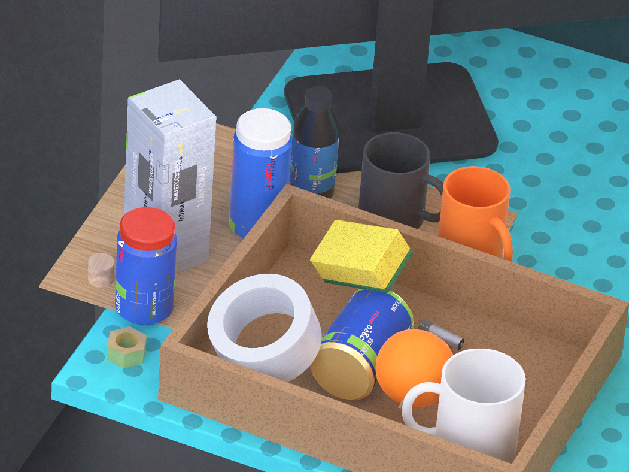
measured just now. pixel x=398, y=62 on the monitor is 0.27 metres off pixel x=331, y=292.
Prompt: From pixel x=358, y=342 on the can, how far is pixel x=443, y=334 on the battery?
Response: 0.13 metres

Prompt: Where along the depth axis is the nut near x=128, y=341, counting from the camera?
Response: 3.53 metres

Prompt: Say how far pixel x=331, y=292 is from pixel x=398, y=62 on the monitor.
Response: 0.27 metres

